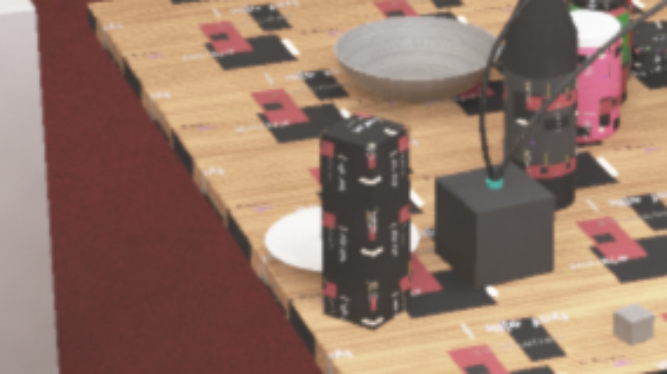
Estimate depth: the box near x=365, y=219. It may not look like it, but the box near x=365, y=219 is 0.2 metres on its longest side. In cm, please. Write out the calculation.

True span = 20.0 cm (given)
Edges: (365, 114), (365, 328)
Span in pixels = 328 - 114 = 214 px
Focal length ≈ 2980 px
Depth = focal length × true span / span in pixels = 2980 × 20.0 / 214 = 278.5 cm
